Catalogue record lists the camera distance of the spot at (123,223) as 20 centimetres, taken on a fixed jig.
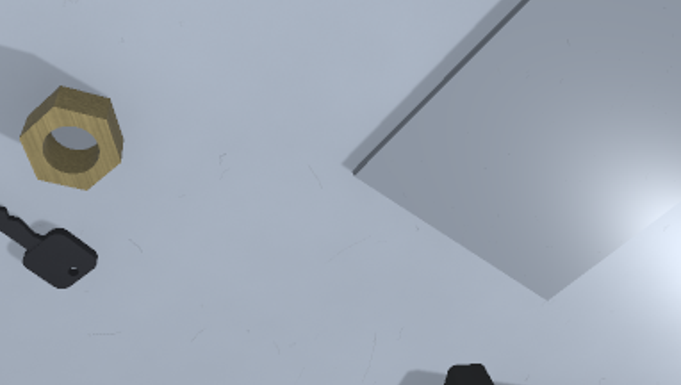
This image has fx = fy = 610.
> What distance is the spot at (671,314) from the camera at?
29.4 centimetres
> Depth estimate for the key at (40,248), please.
19.3 centimetres
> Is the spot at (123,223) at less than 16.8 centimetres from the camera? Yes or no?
no
